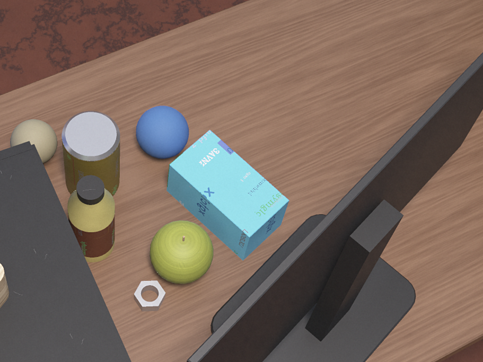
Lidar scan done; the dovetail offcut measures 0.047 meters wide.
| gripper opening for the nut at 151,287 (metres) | 0.036 |
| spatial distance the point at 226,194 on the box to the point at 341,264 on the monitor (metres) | 0.231 |
